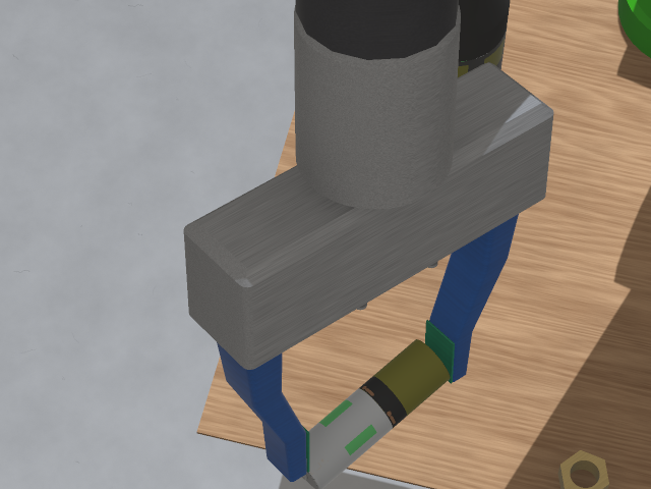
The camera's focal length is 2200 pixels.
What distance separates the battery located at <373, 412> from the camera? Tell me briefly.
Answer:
The battery located at <373, 412> sits about 0.871 m away.
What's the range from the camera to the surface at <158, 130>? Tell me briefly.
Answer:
Depth: 2.452 m.
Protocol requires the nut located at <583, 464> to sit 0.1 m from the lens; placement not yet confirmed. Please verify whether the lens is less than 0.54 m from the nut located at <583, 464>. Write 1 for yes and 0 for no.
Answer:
0
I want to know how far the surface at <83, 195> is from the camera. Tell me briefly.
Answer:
I'd estimate 2.413 m.
